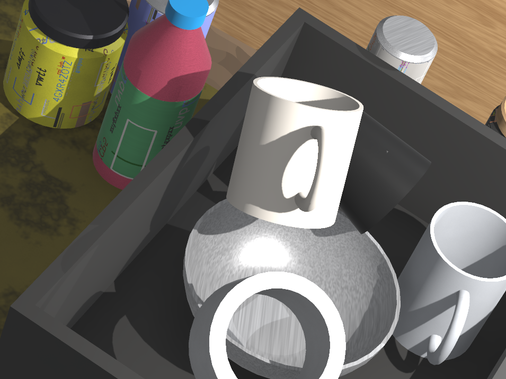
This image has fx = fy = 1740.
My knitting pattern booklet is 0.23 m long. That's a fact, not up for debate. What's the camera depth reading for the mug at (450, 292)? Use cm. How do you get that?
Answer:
Real span ≈ 12.8 cm
Edges: (412, 351), (495, 211)
Apparent span = √((495 − 412)² + (351 − 211)²) = 163 px
Depth = focal length × real span / apparent span = 1740 × 12.8 / 163 = 136.6 cm
